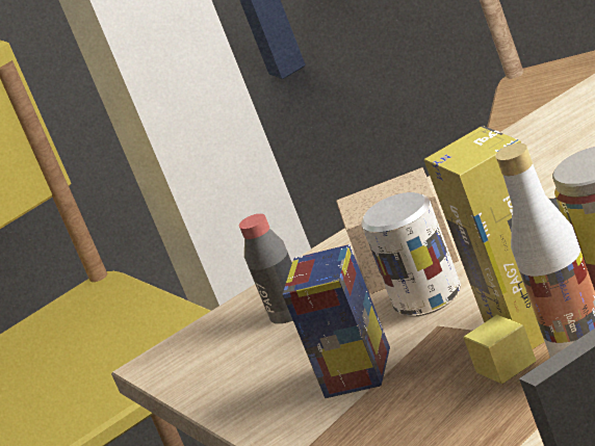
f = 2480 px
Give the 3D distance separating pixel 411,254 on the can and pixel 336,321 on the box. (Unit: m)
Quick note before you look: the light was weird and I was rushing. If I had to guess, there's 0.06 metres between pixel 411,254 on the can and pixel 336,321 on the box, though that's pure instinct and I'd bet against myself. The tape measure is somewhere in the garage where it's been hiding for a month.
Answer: ~0.14 metres
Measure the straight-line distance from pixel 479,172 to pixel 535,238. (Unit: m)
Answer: ~0.1 metres
